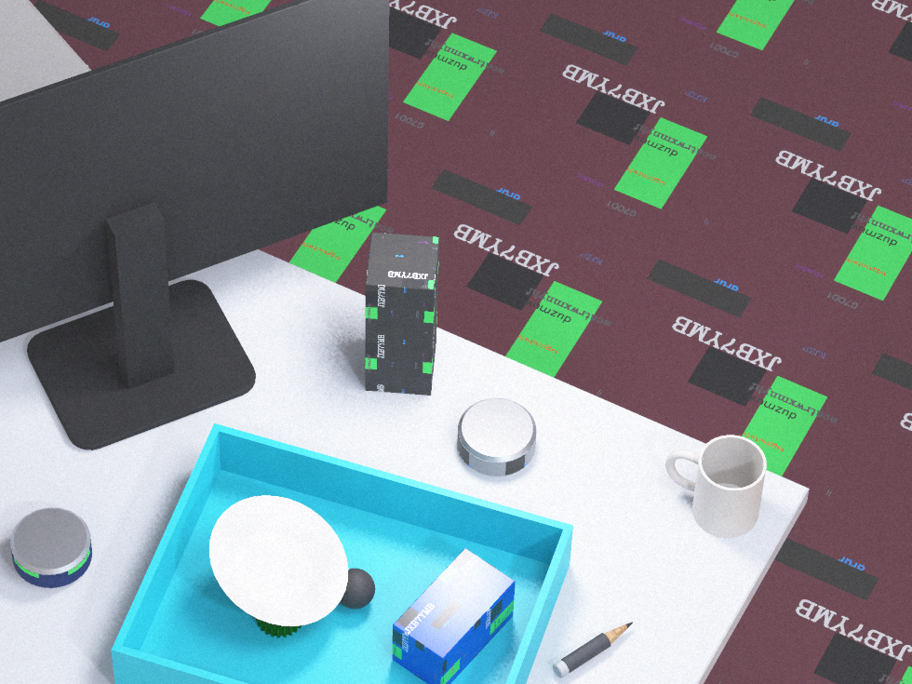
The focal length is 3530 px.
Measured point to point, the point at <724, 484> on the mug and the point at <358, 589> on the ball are 0.43 meters apart.
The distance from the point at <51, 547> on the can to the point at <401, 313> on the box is 0.45 meters.
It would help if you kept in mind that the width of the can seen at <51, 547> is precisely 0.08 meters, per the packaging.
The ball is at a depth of 3.49 meters.
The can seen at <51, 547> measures 0.08 meters across.
